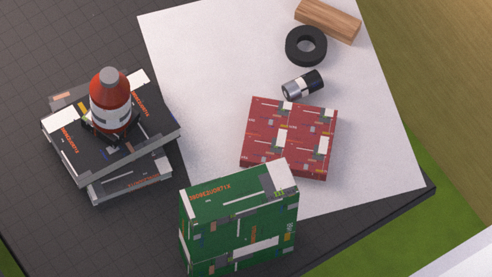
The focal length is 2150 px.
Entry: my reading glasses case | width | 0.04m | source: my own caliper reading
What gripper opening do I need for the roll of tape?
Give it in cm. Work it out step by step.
Depth: about 348.6 cm
Edges: (285, 46), (326, 46)
Apparent span = 326 - 285 = 41 px
True span = depth * apparent span / focal length = 348.6 * 41 / 2150 = 6.6 cm
